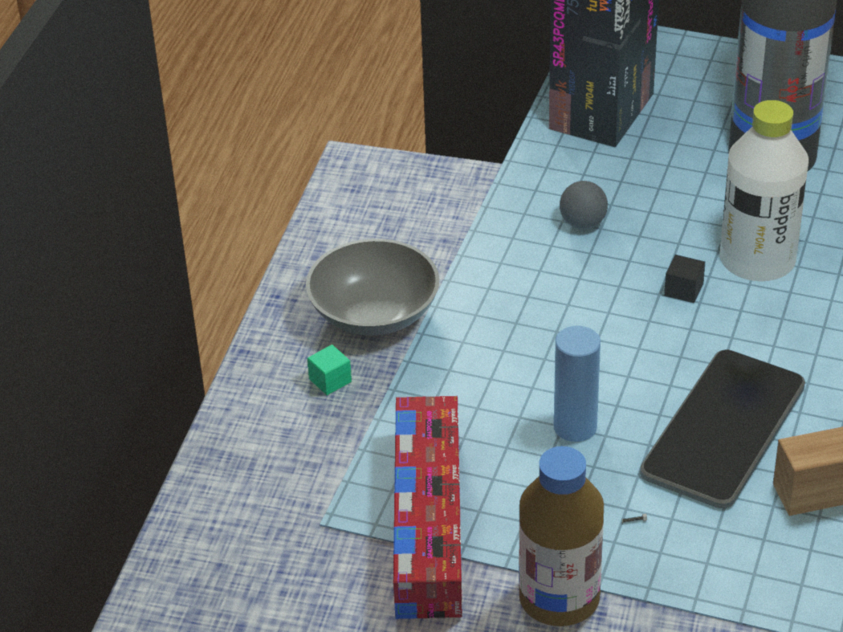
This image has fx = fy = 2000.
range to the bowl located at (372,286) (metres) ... 1.59
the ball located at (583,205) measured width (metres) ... 0.04
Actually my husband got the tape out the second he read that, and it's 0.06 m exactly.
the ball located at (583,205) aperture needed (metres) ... 0.06
